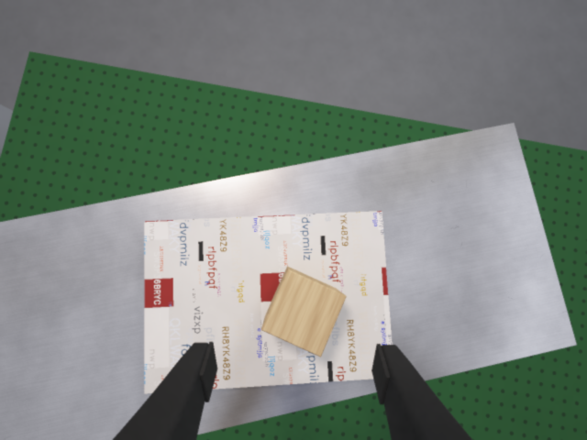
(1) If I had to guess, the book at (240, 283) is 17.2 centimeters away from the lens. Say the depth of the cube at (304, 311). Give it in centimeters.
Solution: 22.2 centimeters
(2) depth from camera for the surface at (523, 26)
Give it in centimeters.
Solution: 101.6 centimeters
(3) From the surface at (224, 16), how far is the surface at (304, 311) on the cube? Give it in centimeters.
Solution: 108.6 centimeters
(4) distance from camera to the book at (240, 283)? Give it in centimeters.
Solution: 27 centimeters
